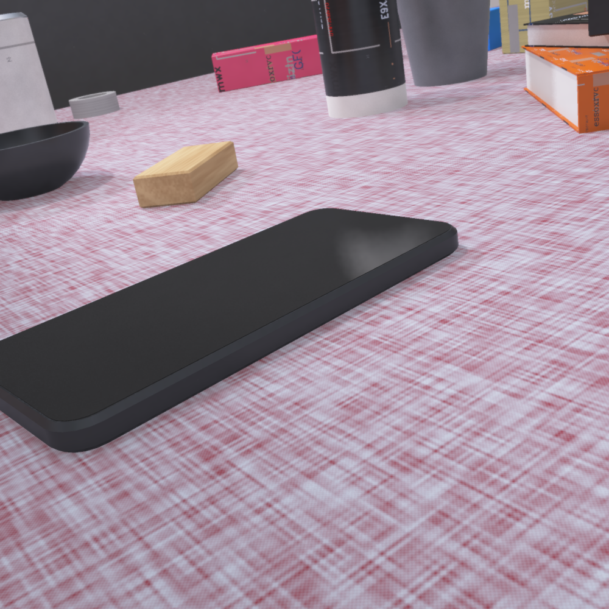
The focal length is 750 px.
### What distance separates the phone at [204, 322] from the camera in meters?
0.207

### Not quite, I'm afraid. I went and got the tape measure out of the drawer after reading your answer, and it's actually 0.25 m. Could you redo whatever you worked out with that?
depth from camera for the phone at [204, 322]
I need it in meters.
0.25

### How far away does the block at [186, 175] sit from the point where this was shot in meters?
0.44

